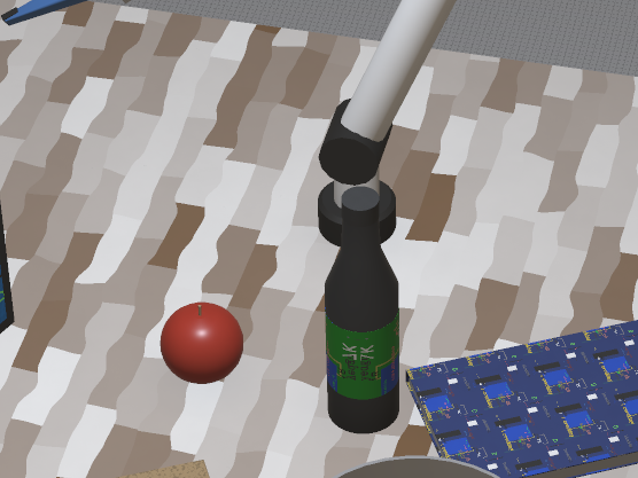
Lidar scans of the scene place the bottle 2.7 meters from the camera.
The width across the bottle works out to 0.07 meters.
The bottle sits 2.7 meters from the camera.
